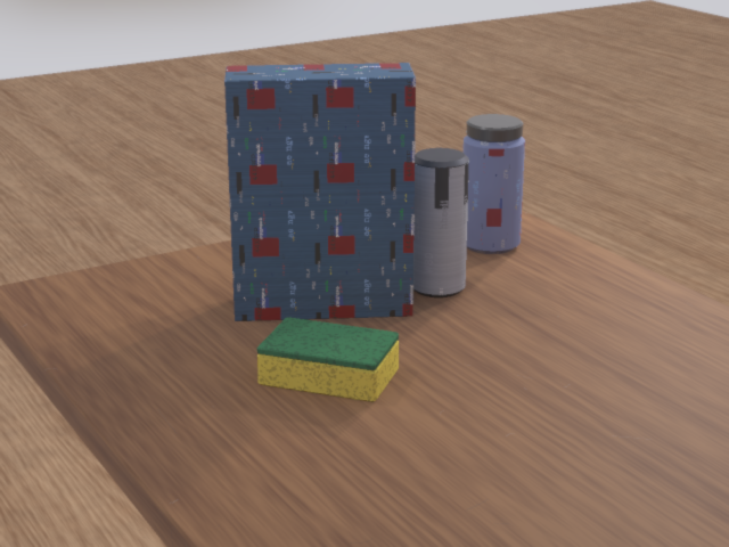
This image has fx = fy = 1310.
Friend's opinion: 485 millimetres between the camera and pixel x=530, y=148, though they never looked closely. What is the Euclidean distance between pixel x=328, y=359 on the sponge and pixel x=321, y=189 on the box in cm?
17.8 centimetres

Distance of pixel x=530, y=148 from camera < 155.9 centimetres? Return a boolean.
false

